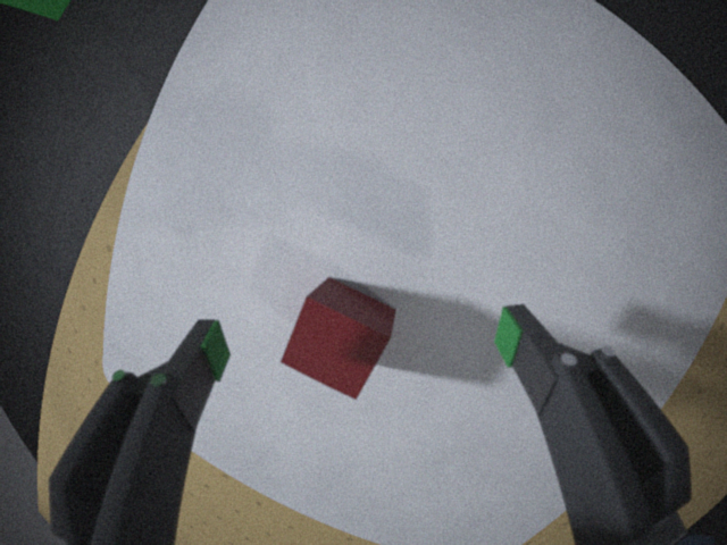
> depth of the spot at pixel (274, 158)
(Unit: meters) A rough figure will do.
Approximately 0.14 metres.
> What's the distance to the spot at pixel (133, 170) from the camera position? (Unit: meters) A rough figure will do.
About 0.16 metres from the camera.
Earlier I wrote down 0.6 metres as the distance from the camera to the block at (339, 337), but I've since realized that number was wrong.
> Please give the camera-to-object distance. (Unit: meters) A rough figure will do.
Approximately 0.12 metres.
